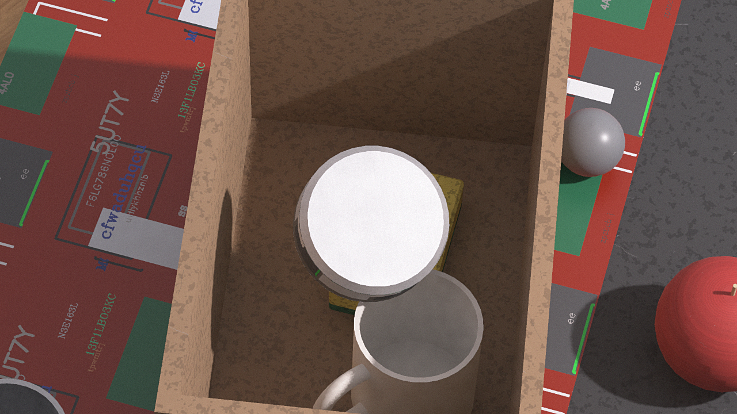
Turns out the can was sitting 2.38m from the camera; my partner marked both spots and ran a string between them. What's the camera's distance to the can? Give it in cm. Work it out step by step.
Depth = 238.0 cm (given)
Answer: 238.0 cm
